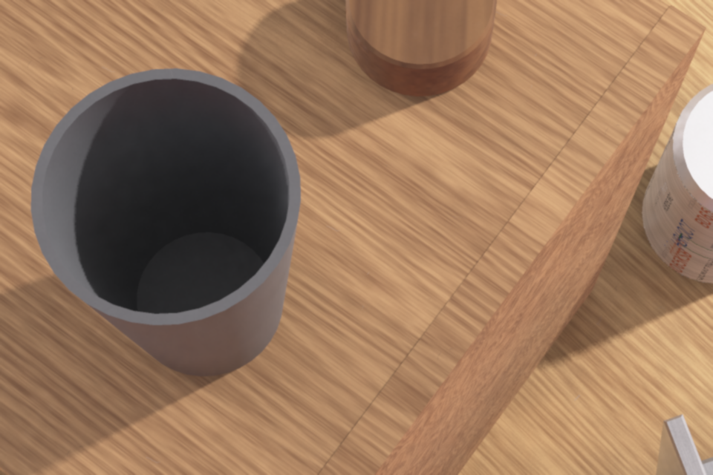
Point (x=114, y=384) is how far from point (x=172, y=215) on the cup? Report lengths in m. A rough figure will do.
Approx. 0.06 m
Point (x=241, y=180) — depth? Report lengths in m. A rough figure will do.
Approx. 0.52 m
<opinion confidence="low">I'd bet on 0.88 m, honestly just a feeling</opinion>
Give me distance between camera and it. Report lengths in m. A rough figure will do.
Approx. 0.52 m
